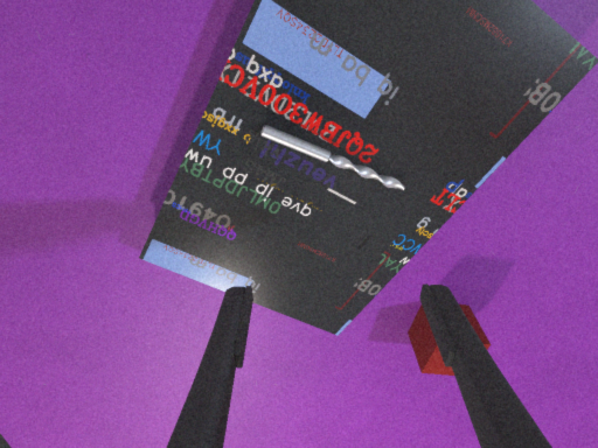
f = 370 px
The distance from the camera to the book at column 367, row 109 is 150 mm.
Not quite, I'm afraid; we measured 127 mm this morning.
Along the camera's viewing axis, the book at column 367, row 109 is 127 mm out.
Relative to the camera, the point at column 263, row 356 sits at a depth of 224 mm.
